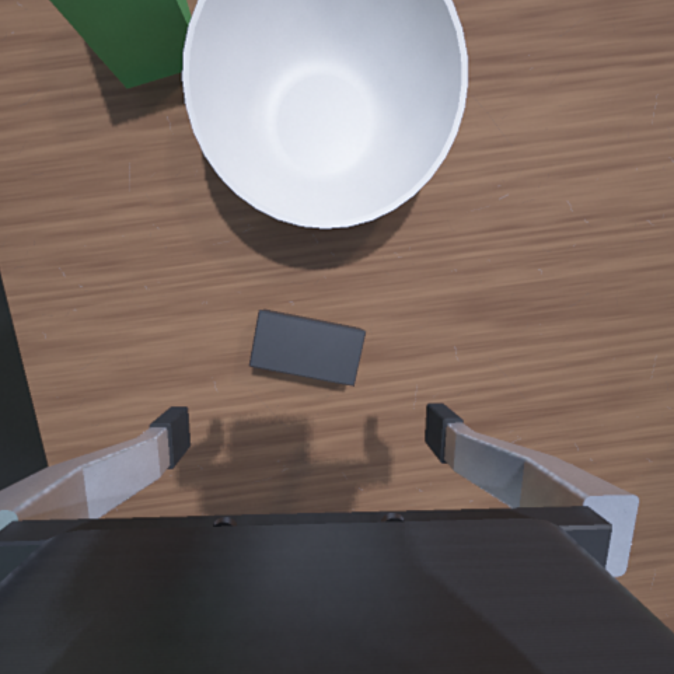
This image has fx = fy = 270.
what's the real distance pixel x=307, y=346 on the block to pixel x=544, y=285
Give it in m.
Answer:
0.173
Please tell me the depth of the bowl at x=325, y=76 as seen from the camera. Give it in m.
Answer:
0.165
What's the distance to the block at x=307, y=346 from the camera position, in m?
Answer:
0.166
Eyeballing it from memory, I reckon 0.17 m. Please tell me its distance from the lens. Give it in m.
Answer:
0.166
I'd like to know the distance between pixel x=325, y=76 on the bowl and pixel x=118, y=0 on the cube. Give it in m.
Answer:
0.109
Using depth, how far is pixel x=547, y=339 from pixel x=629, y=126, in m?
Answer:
0.149
